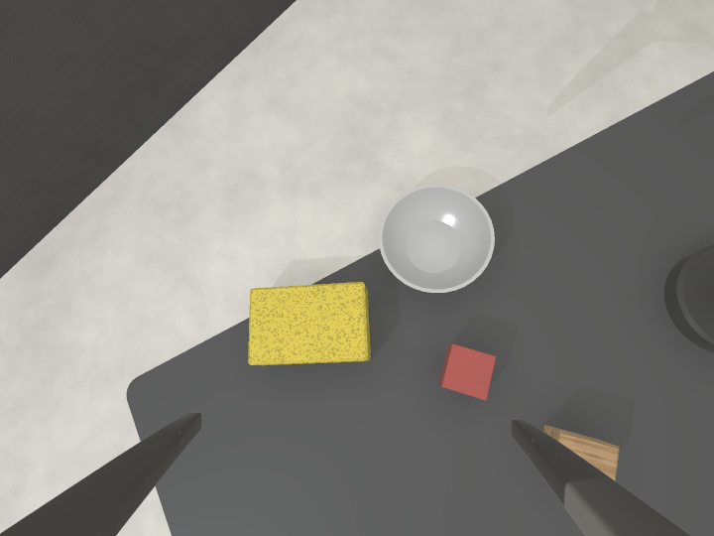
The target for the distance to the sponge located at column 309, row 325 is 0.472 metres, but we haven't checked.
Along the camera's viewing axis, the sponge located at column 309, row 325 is 0.342 metres out.
